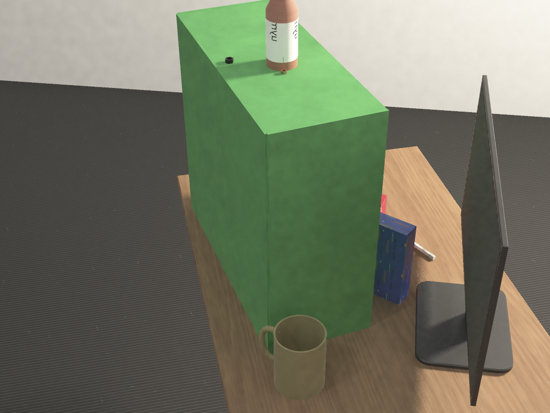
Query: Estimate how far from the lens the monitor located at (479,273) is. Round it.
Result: About 127 cm
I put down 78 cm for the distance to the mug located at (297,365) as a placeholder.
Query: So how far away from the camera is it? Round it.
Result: About 131 cm
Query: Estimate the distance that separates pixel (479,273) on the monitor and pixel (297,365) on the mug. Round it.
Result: About 32 cm
